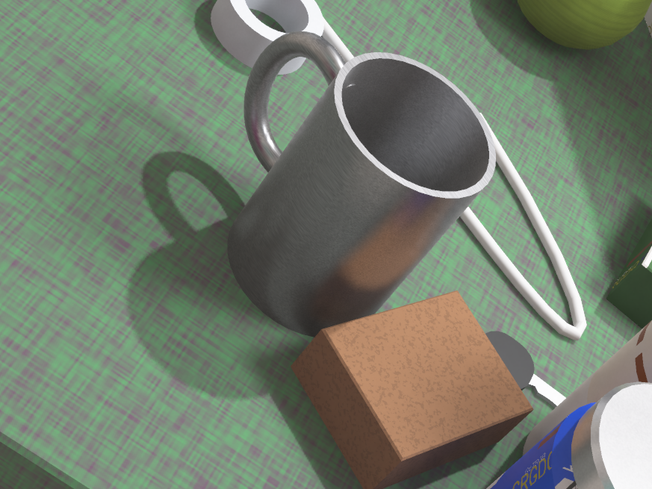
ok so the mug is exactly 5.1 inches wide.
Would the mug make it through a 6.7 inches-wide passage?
yes
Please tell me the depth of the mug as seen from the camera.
24.5 inches
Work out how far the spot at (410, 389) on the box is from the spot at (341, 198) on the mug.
3.6 inches
